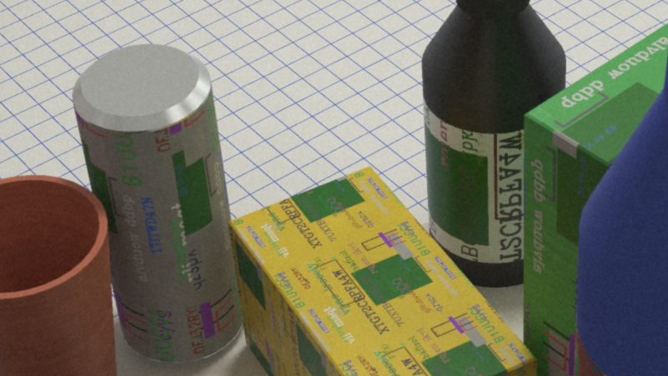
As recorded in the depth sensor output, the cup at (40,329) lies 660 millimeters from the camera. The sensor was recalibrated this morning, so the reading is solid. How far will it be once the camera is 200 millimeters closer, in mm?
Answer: Going by the figure you gave, it's 460 millimeters.
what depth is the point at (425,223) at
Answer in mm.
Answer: In camera coordinates, the point at (425,223) has a depth of 801 millimeters.
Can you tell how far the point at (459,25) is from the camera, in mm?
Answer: The z-distance from the camera to the point at (459,25) is 701 millimeters.
